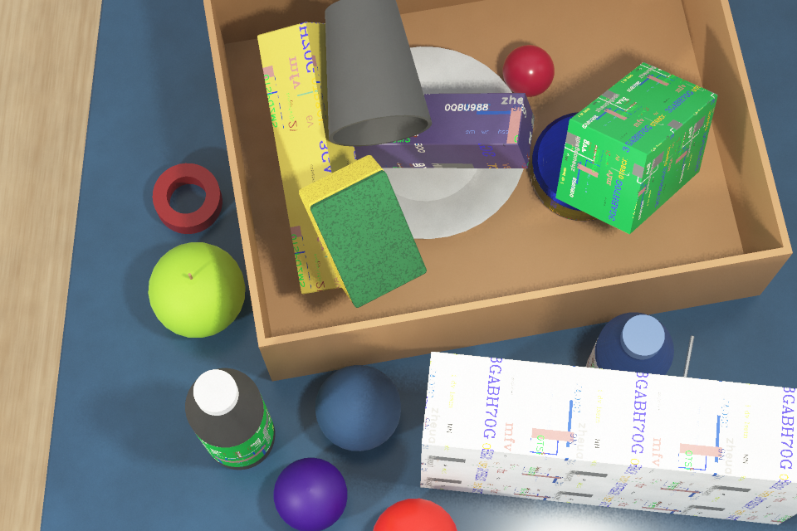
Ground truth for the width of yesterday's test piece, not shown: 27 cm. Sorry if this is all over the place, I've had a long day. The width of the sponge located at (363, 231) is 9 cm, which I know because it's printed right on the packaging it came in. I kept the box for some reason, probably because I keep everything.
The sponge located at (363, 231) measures 9 cm across.
